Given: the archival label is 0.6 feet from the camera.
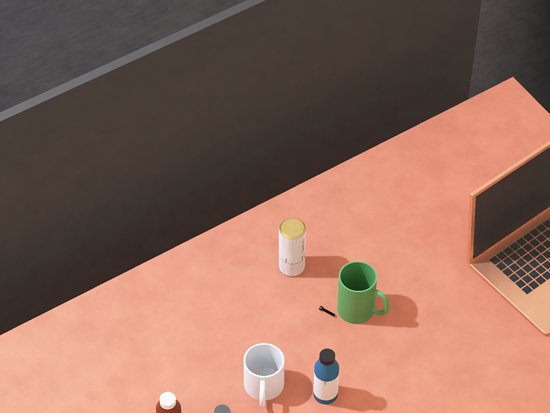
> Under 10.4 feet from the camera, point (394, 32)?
No
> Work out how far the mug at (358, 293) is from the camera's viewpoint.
11.1 feet
